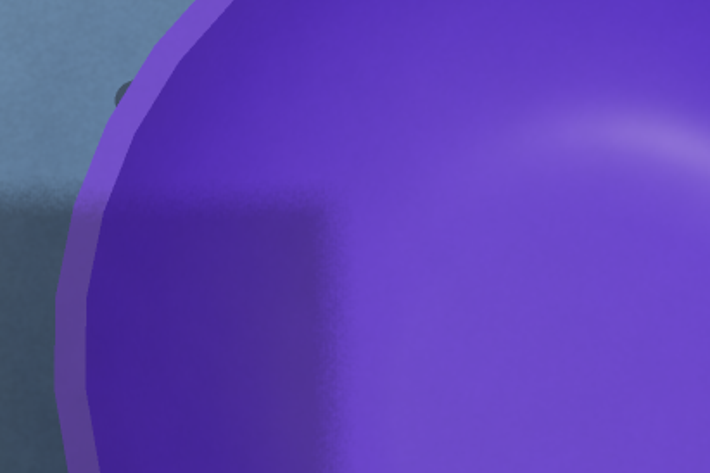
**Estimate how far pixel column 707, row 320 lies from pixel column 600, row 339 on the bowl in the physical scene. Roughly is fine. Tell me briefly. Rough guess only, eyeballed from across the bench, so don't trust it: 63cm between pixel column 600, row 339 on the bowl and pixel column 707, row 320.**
About 1cm apart.

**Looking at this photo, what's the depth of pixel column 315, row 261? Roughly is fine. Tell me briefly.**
37cm.

